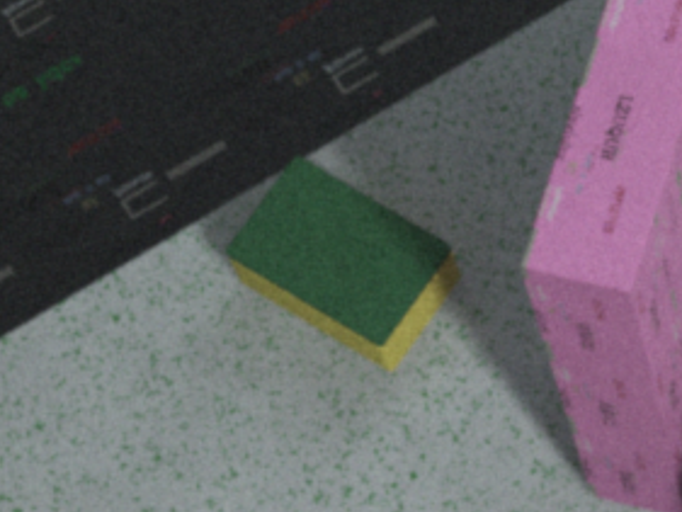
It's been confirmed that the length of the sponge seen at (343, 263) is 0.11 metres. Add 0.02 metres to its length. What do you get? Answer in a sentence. Going by the figure you gave, it's 0.13 metres.
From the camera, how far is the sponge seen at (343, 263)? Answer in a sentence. That's 1.9 metres.
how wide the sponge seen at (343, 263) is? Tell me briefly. 0.07 metres
